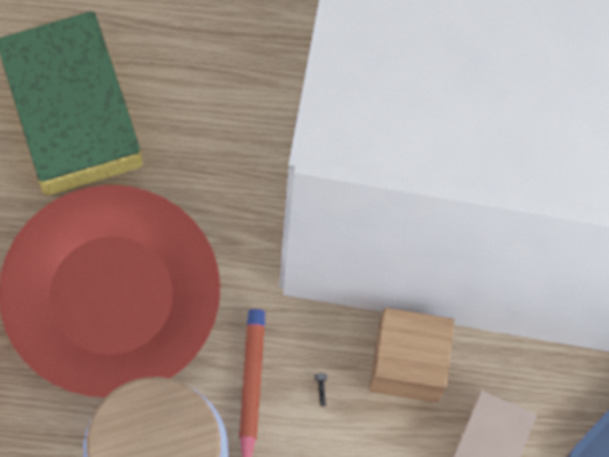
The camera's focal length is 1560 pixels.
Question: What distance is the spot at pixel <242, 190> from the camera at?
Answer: 1.086 meters

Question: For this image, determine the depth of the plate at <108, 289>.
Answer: 1.054 meters

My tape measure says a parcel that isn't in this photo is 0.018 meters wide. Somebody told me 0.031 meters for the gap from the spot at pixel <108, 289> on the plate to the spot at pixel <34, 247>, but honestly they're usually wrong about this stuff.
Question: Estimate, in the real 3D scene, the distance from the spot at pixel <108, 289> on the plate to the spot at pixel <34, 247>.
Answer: 0.057 meters

